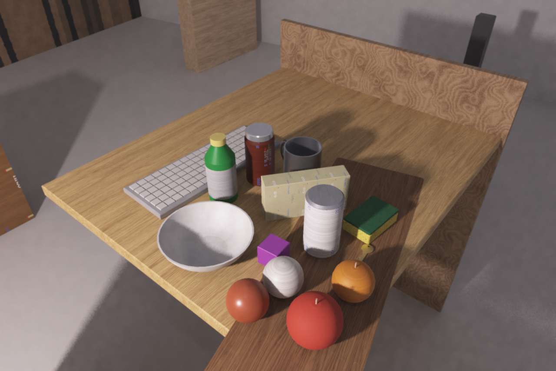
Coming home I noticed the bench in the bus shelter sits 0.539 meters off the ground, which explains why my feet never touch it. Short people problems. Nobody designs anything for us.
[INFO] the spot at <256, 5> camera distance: 3.538 meters.
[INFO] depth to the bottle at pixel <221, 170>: 0.834 meters.
